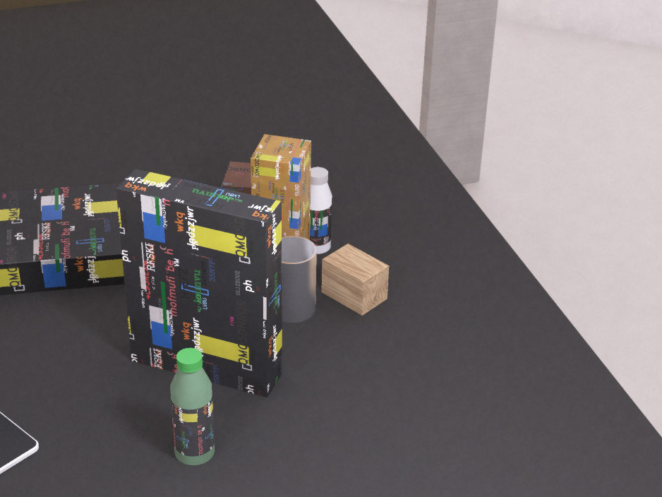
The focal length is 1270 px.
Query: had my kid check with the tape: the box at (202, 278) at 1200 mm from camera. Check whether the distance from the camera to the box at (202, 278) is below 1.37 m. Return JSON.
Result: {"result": true}
